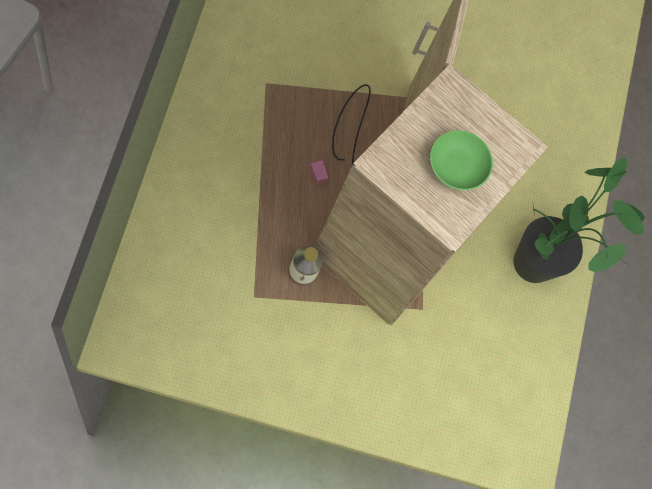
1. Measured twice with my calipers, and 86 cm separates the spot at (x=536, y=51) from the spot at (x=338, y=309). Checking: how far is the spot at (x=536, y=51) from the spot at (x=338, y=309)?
86 cm
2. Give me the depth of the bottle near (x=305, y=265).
237 cm
